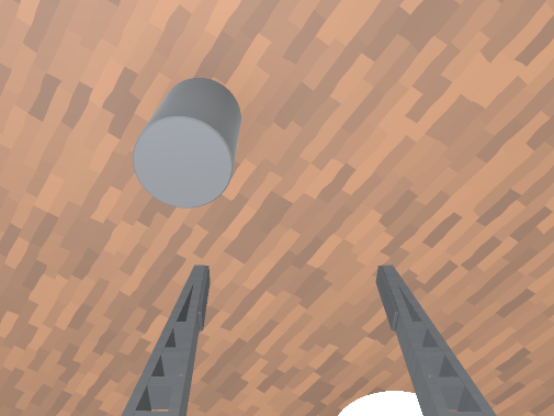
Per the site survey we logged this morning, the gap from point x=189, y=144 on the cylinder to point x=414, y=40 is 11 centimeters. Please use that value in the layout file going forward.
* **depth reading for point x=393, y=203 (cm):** 24.6
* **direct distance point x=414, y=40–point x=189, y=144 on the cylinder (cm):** 11
